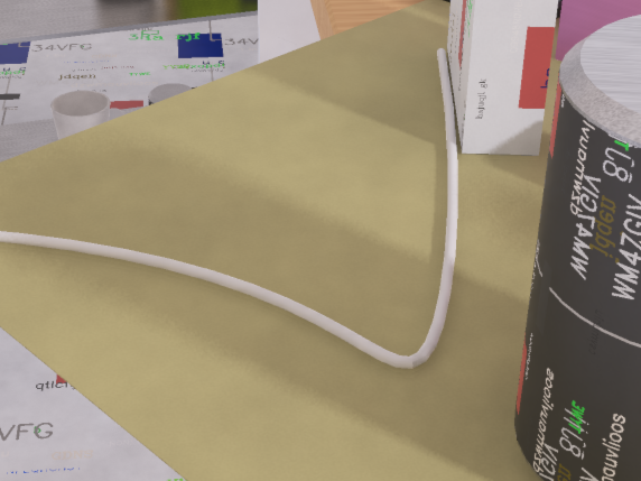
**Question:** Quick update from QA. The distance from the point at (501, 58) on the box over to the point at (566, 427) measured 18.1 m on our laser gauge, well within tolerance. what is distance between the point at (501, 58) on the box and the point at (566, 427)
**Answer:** That 18.1 m doesn't fit this picture. I'd estimate 18.1 centimetres.

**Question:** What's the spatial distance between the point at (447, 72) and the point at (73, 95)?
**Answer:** 132.5 centimetres

